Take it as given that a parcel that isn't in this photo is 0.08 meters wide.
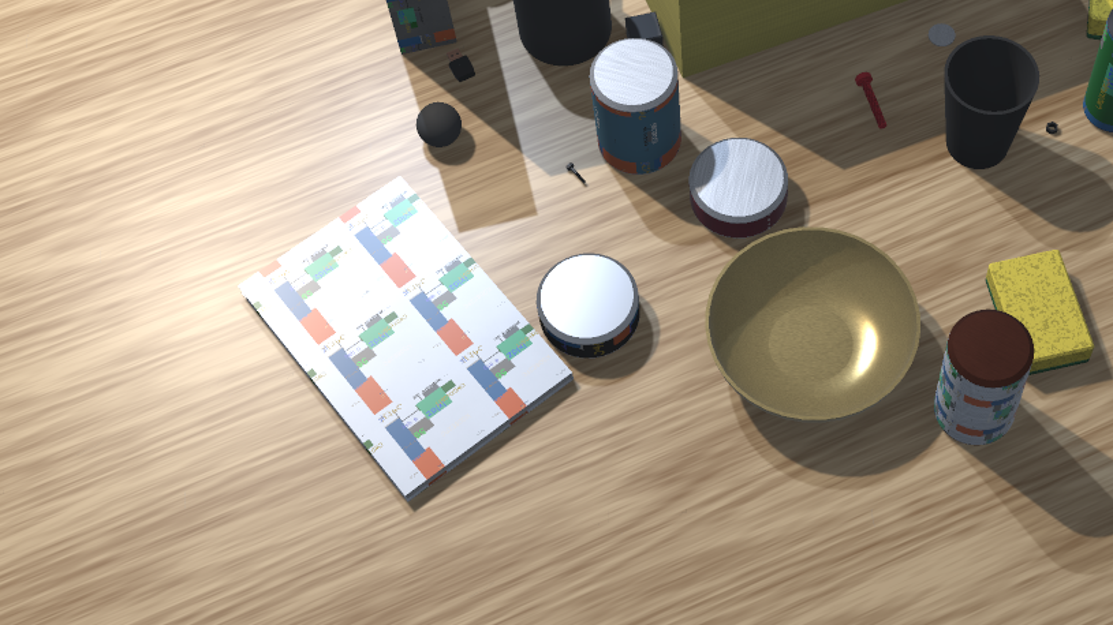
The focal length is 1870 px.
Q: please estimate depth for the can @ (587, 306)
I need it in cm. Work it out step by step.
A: Real size ≈ 8.5 cm
Edges: (537, 306), (639, 306)
Size in pixels = 639 - 537 = 102 px
Depth = focal length * real size / size in pixels = 1870 * 8.5 / 102 = 155.8 cm
